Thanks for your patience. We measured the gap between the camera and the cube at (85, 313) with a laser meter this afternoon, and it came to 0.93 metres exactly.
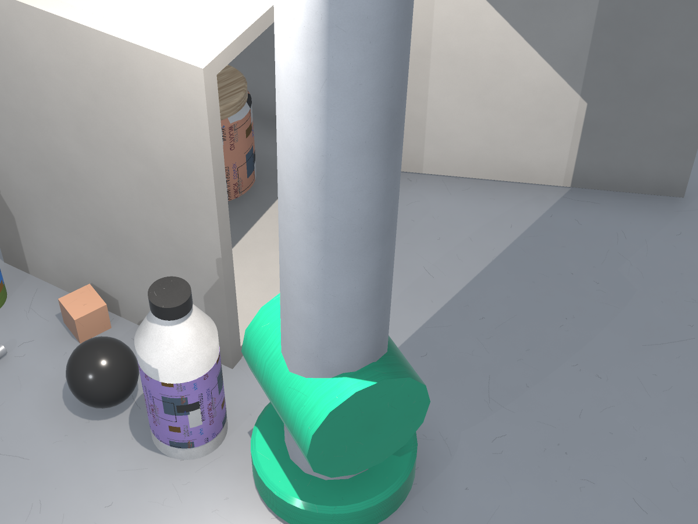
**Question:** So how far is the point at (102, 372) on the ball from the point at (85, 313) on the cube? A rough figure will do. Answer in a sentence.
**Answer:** As the crow flies, the point at (102, 372) on the ball to the point at (85, 313) on the cube is 0.08 metres.

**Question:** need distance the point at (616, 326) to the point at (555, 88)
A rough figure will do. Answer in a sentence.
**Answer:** Measured in 3D, the distance from the point at (616, 326) to the point at (555, 88) is 0.21 metres.

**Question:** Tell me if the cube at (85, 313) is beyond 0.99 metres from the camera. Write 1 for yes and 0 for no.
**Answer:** 0

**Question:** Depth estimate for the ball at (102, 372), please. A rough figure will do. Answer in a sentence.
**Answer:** The camera sees the ball at (102, 372) at a depth of 0.86 metres.

